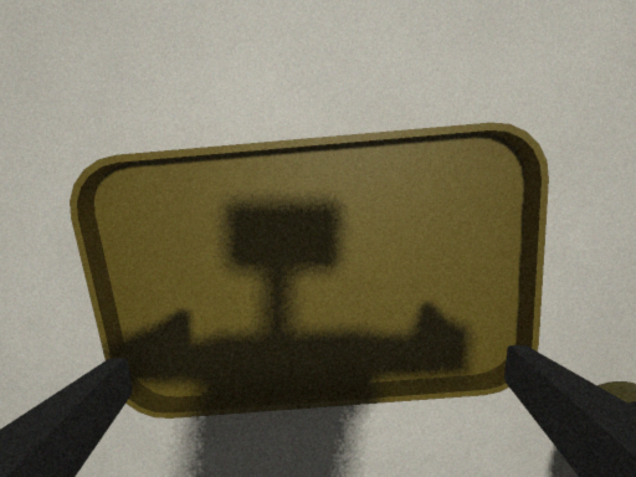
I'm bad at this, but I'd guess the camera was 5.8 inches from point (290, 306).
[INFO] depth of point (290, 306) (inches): 6.7
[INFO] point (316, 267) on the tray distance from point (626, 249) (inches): 5.7
